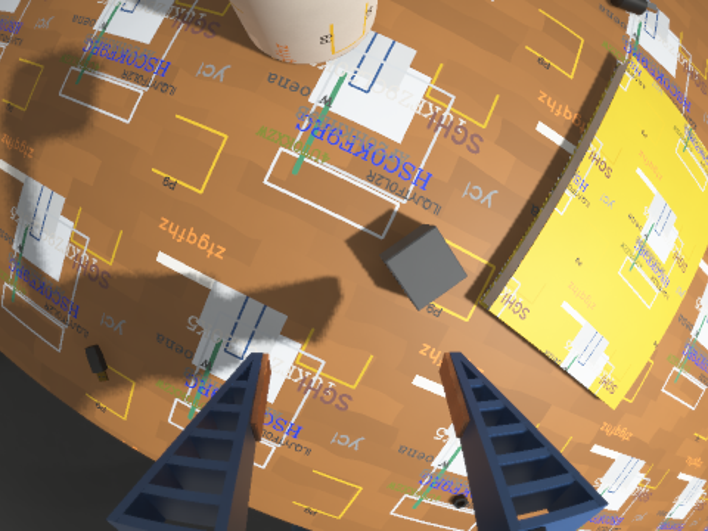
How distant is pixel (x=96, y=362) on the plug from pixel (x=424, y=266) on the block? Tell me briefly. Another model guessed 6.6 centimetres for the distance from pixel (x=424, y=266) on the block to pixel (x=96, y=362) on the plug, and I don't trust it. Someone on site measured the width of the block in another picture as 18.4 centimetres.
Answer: Roughly 20.5 centimetres.
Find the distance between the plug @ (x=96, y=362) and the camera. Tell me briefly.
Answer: It's roughly 19.5 centimetres from the lens.
